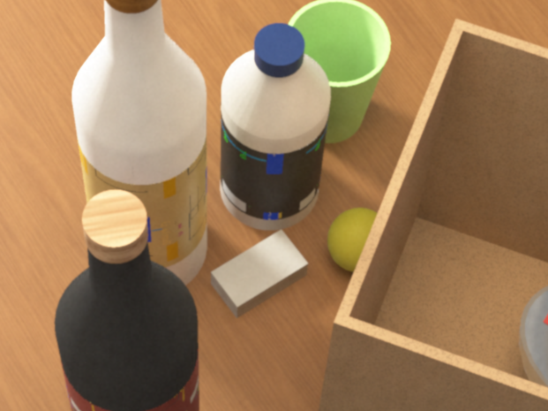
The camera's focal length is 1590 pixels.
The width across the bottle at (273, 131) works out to 6.5 centimetres.
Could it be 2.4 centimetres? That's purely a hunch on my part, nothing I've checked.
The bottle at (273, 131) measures 6.5 centimetres across.
